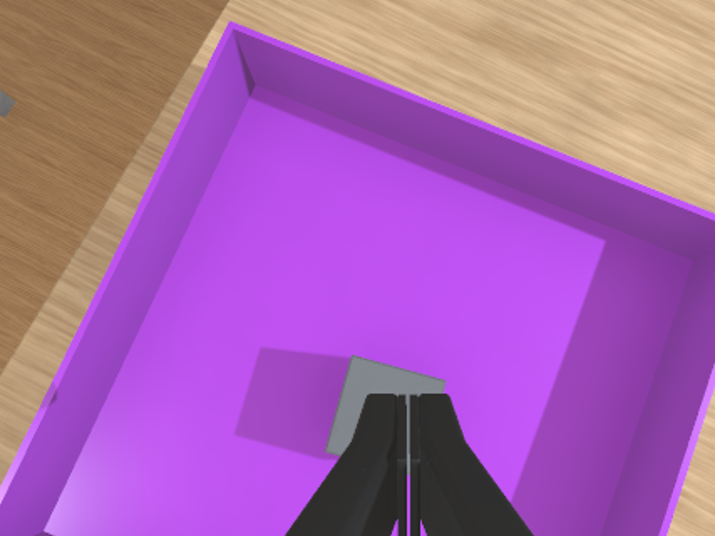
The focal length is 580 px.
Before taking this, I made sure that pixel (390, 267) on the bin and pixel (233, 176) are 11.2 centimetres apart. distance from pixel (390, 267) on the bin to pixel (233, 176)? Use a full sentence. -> The straight-line distance between pixel (390, 267) on the bin and pixel (233, 176) is 11.2 centimetres.
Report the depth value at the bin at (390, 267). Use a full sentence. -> The range from the camera to the bin at (390, 267) is 35.1 centimetres.
